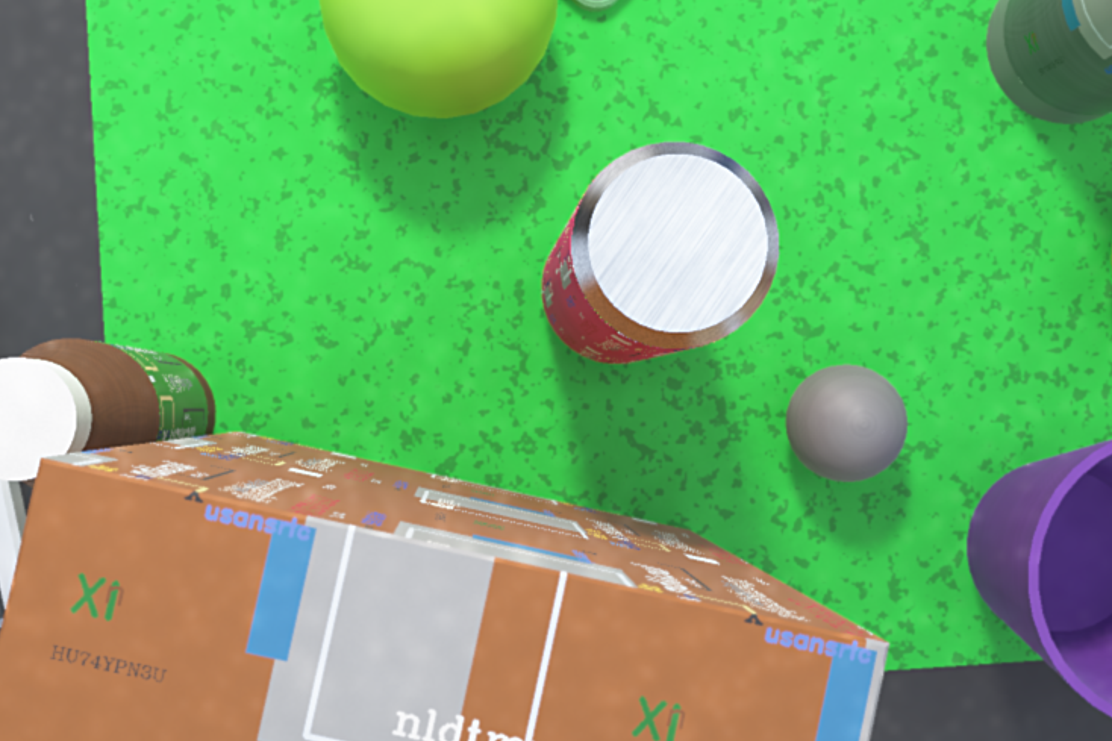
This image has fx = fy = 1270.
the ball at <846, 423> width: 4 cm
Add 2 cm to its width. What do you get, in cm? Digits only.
6
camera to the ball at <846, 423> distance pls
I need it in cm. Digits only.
42.9
